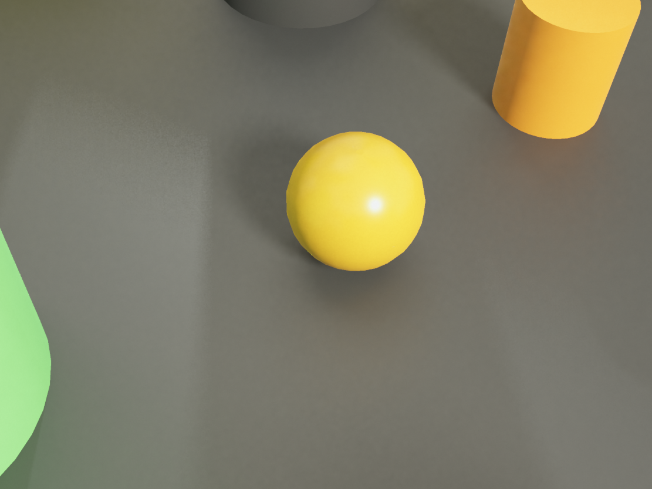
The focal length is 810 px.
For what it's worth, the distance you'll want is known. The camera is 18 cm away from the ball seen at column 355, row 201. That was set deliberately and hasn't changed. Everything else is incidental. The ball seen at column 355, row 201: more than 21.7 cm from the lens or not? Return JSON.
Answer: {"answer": false}
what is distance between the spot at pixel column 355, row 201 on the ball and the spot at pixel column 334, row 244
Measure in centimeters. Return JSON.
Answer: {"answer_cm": 1.2}
